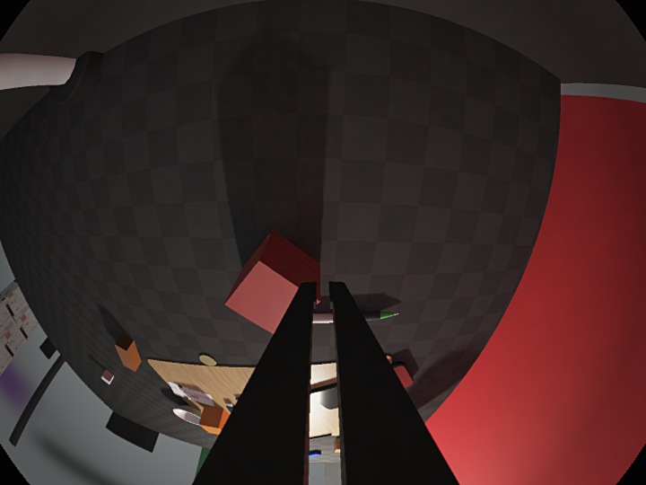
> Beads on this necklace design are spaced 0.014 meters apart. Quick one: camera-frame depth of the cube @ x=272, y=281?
Somewhere near 0.15 meters.
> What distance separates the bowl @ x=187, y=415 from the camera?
0.36 meters or so.
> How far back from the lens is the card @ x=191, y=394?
The card @ x=191, y=394 sits about 0.32 meters away.
